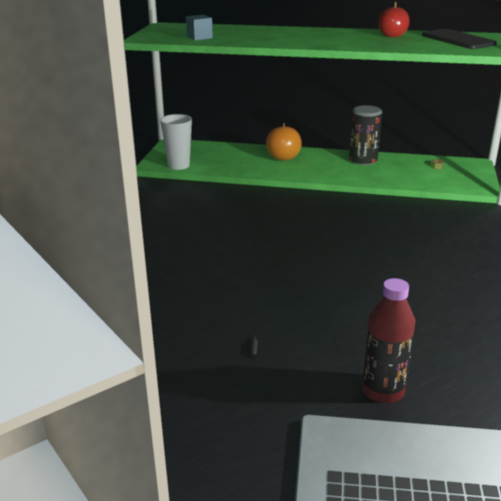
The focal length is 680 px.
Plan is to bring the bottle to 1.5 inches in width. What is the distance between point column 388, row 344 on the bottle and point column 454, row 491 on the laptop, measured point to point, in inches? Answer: Between point column 388, row 344 on the bottle and point column 454, row 491 on the laptop, the distance is 7.4 inches.
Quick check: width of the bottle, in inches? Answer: The width of the bottle is 2.1 inches.
